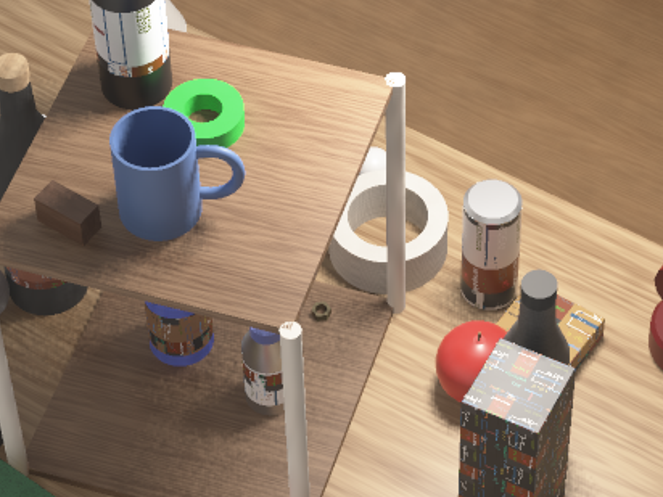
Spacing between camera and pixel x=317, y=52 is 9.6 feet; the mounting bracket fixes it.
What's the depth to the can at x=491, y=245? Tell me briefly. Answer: 6.3 feet.
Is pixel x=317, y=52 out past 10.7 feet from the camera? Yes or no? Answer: No
